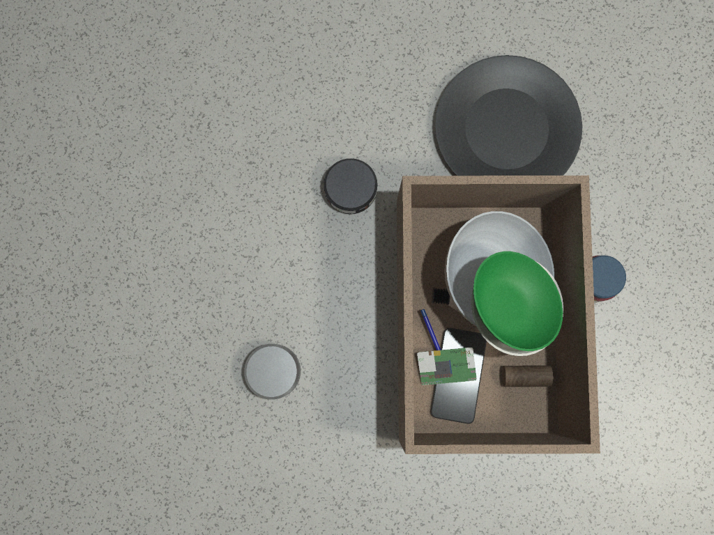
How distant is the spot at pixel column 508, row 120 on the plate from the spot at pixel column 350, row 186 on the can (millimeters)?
Around 285mm

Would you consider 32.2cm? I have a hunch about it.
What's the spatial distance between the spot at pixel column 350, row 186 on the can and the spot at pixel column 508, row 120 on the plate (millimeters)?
Around 285mm

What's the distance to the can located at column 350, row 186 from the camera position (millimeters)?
Around 1203mm

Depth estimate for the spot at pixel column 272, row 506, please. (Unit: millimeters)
Around 1178mm

